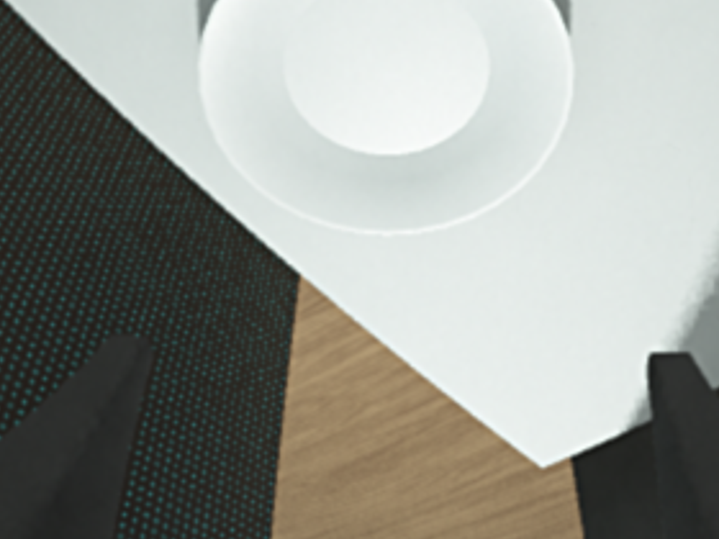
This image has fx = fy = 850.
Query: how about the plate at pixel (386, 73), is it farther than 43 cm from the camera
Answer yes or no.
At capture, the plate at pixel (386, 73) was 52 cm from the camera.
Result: yes
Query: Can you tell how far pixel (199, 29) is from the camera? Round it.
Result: 51 cm from the camera.
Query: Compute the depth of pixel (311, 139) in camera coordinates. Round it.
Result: 55 cm from the camera.
